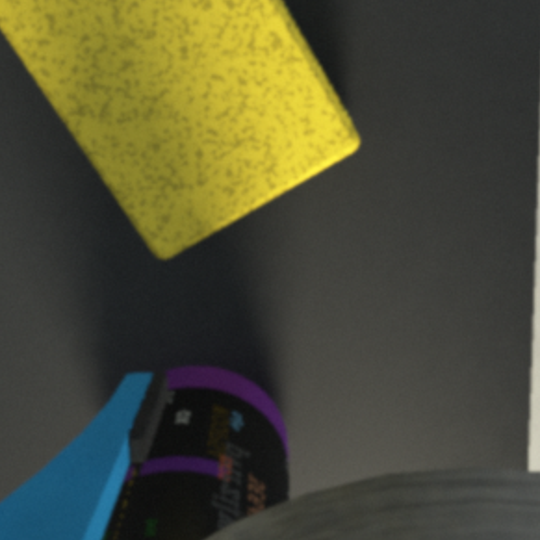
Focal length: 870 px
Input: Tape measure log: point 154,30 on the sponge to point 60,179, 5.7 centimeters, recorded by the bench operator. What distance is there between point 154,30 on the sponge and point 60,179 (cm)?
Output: Using the given value, 5.7 centimeters.
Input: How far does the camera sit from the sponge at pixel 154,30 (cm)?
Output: Depth: 17.5 centimeters.
